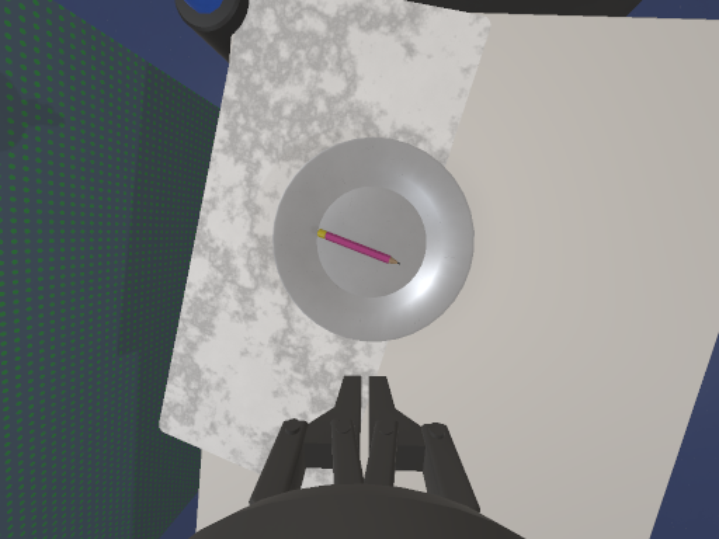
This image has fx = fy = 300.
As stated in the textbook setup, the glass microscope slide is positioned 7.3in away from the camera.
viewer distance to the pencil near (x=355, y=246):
14.2in
